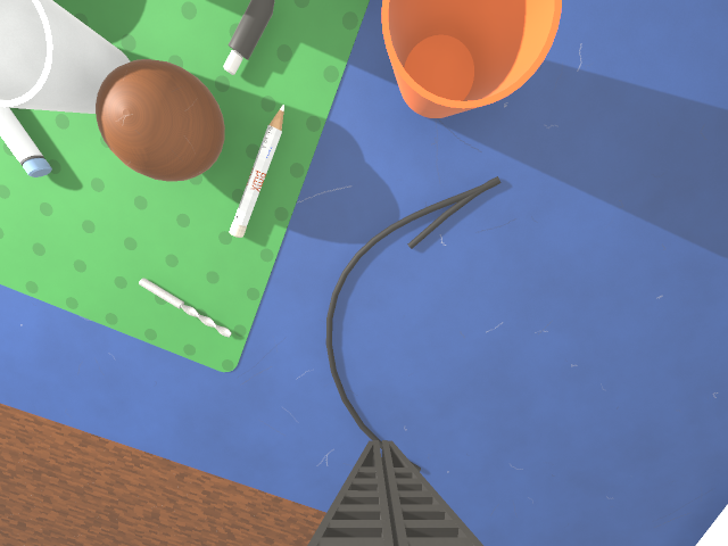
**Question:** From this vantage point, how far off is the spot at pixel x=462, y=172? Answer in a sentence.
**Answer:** Along the camera's viewing axis, the spot at pixel x=462, y=172 is 25.7 centimeters out.

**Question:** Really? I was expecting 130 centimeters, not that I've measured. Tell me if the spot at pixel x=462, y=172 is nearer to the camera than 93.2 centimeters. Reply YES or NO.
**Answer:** YES

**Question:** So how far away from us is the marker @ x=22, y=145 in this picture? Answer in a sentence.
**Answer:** The marker @ x=22, y=145 sits 25.4 centimeters from the camera.

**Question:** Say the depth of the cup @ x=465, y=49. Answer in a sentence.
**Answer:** The camera sees the cup @ x=465, y=49 at a depth of 23.4 centimeters.

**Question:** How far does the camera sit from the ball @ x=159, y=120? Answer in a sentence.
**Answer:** The z-distance from the camera to the ball @ x=159, y=120 is 19.4 centimeters.

